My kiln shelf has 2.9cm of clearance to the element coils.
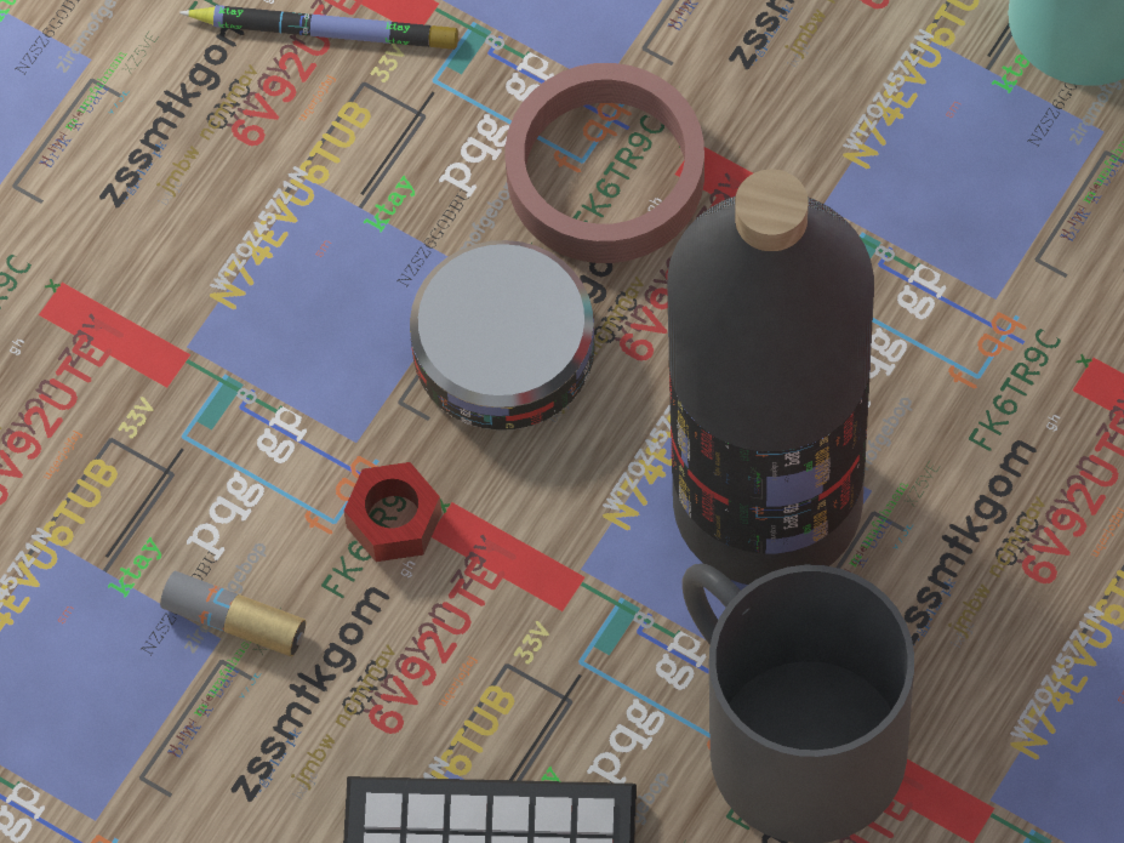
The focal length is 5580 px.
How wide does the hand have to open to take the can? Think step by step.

Distance ≈ 257.4 cm
Edge pixels: (411, 340), (593, 330)
Apparent span = √((593 − 411)² + (340 − 330)²) = 182 px
Physical span = distance × apparent span ÷ focal length = 257.4 × 182 ÷ 5580 = 8.4 cm
